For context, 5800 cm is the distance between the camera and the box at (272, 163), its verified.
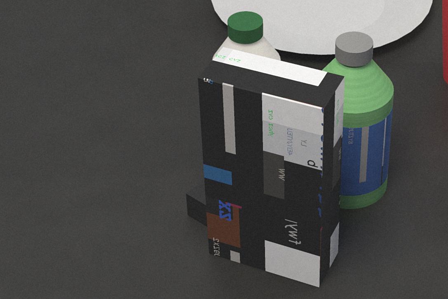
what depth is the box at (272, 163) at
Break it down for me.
5800 cm can't be right, so I'll go by the picture.
Physical span ~ 10.4 cm
Edge pixels: (203, 164), (340, 169)
Span in the image = sqrt((340 - 203)**2 + (169 - 164)**2) = 137 px
Focal length ~ 1120 px
Distance from the camera = focal length * physical span / span in the image = 1120 * 10.4 / 137 = 85.0 cm
